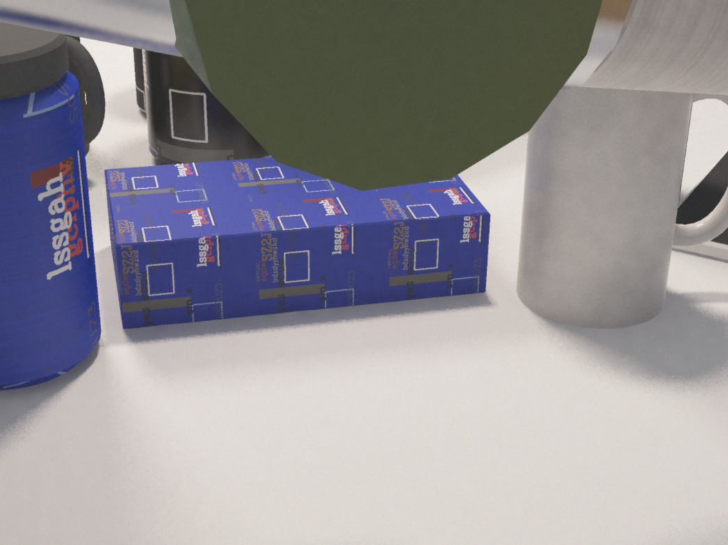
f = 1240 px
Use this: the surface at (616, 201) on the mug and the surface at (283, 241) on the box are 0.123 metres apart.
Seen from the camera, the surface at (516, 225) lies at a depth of 0.554 metres.
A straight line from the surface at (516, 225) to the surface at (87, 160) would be 0.219 metres long.
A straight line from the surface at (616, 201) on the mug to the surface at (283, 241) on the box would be 0.123 metres long.
